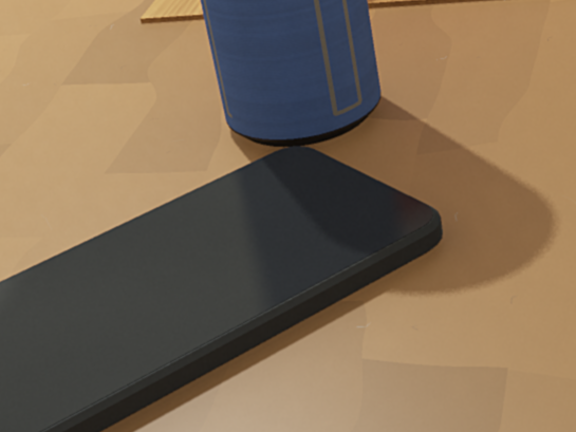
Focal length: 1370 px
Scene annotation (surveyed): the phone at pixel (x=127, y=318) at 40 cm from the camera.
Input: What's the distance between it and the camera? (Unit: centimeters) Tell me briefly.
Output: From what you told me, 40 cm.
